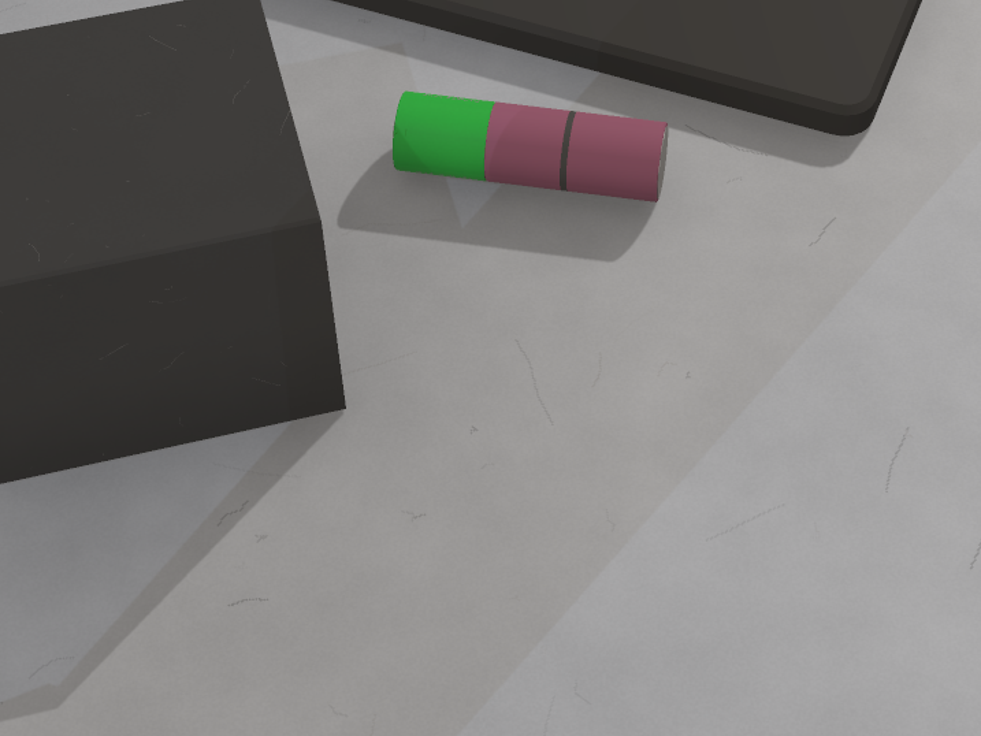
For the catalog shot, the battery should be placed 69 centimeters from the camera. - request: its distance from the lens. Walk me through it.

Physical span ~ 2.0 cm
Edges: (524, 184), (534, 107)
Apparent span = sqrt((534 - 524)**2 + (184 - 107)**2) = 78 px
Focal length ~ 2330 px
Distance from the camera = focal length * physical span / apparent span = 2330 * 2.0 / 78 = 59.7 cm
